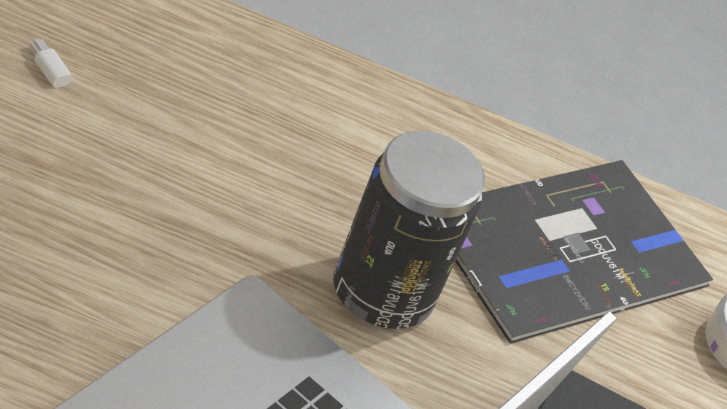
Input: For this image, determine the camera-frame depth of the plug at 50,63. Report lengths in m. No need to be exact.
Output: 1.4 metres
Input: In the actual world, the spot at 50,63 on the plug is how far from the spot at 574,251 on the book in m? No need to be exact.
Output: 0.5 metres
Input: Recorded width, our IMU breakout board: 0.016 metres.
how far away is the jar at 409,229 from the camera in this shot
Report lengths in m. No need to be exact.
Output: 1.3 metres
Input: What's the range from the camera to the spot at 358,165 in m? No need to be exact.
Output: 1.5 metres
